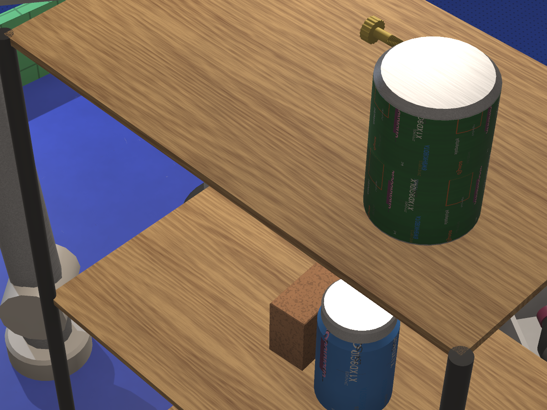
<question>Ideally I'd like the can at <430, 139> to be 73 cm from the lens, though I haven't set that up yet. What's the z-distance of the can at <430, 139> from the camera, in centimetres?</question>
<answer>73.7 cm.</answer>
